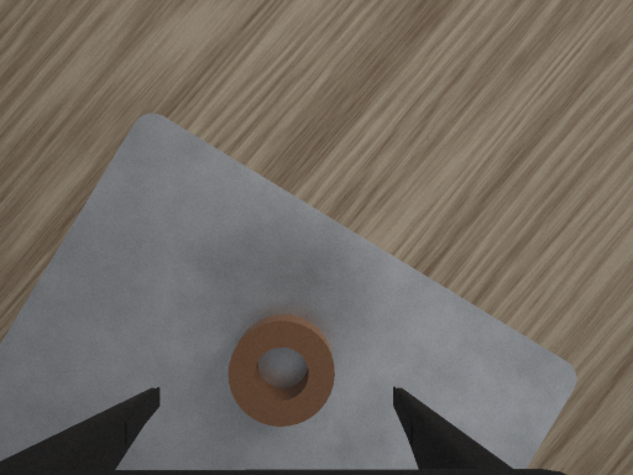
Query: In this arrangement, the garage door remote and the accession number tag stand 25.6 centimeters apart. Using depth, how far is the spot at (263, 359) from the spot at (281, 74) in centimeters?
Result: approximately 18.1 cm
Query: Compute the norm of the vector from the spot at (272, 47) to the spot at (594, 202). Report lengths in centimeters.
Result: approximately 23.2 cm
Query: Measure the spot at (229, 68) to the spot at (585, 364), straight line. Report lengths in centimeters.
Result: approximately 30.1 cm
